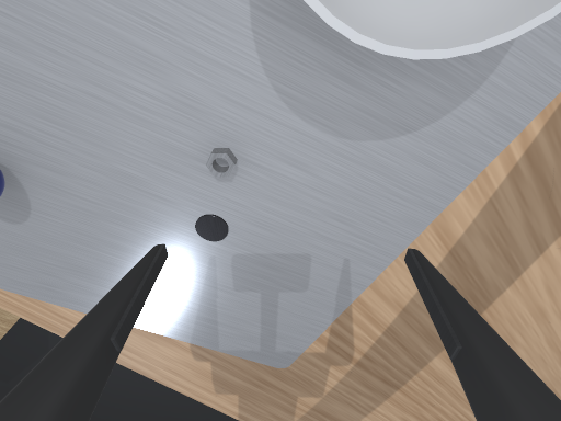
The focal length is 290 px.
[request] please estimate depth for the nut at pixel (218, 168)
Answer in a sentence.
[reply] The distance from the camera to the nut at pixel (218, 168) is 184 mm.
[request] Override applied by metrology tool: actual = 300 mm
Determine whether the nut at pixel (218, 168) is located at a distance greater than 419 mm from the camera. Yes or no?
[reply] no
